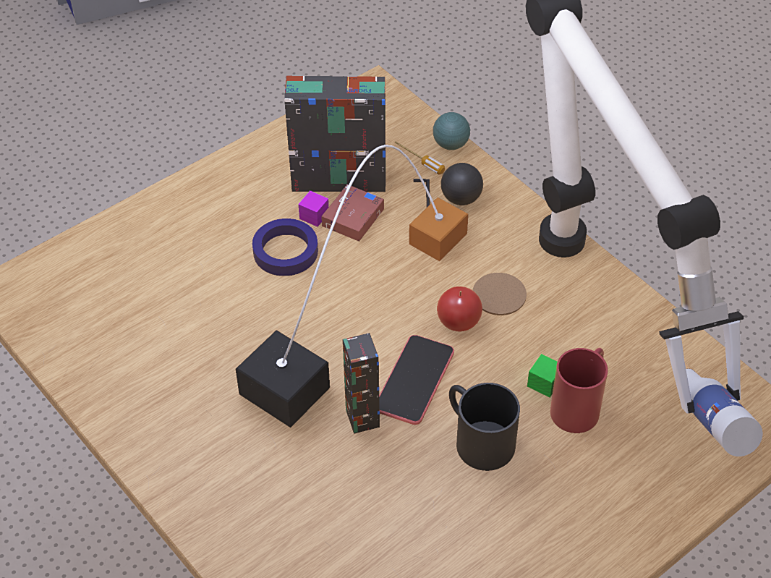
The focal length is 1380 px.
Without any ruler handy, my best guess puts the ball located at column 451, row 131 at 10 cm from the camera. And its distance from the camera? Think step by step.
Physical span: about 6.5 cm
Edges: (432, 131), (469, 131)
Span in the image = 469 - 432 = 37 px
Depth = focal length * physical span / span in the image = 1380 * 6.5 / 37 = 242.4 cm
